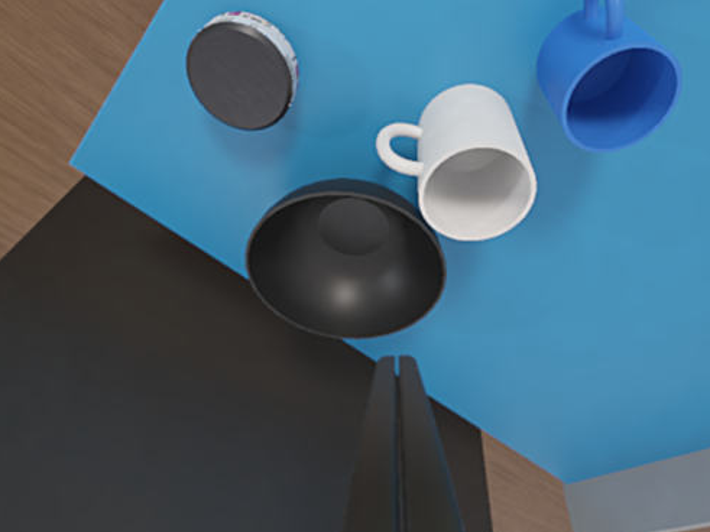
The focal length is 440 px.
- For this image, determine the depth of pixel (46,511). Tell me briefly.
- Approximately 481 millimeters.
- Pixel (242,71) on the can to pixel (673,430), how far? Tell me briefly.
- Looks like 845 millimeters.
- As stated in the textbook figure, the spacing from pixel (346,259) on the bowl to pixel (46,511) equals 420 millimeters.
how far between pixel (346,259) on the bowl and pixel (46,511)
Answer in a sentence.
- The answer is 420 millimeters.
